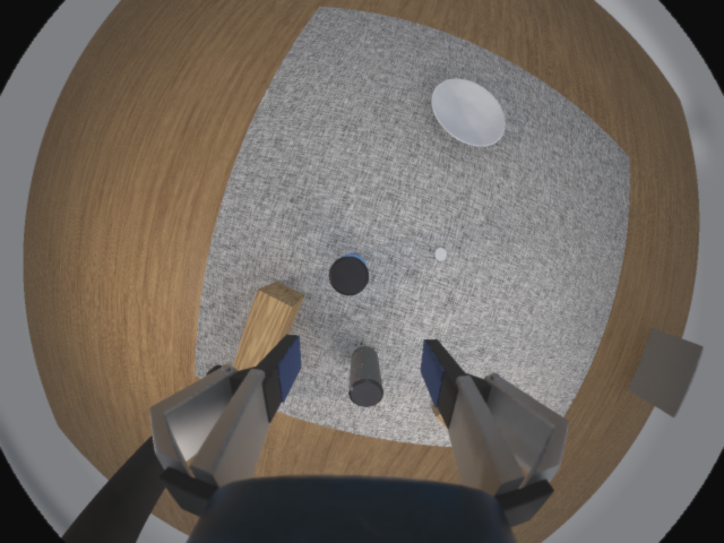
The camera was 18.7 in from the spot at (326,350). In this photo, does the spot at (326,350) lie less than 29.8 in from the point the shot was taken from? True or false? true
